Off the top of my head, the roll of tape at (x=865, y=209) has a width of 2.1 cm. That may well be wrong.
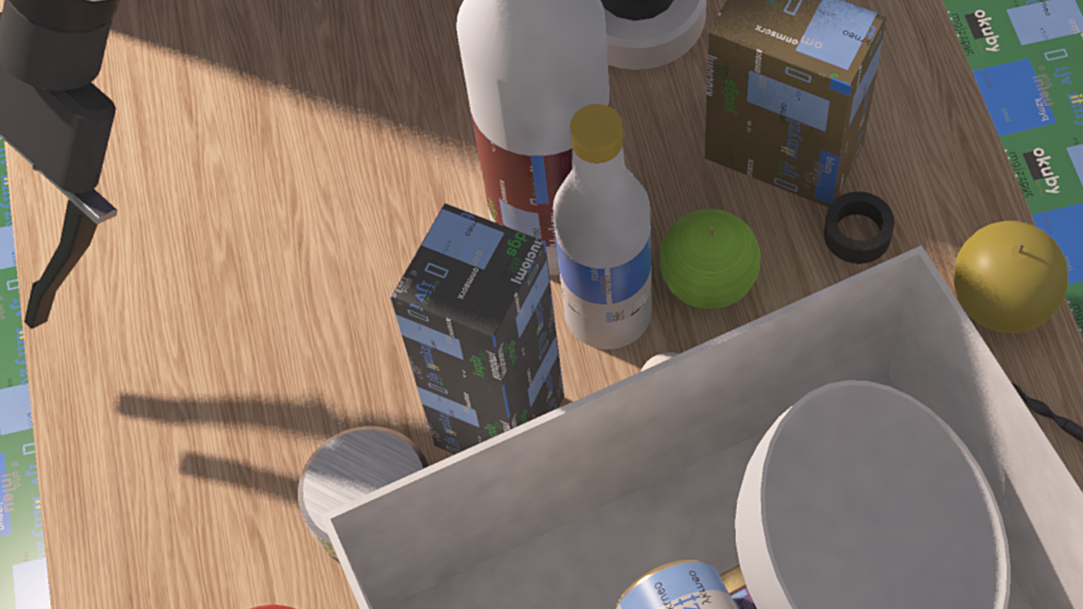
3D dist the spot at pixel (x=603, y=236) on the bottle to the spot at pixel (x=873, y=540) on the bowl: 24.6 cm
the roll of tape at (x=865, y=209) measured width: 4.7 cm
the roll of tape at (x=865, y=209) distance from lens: 124.8 cm
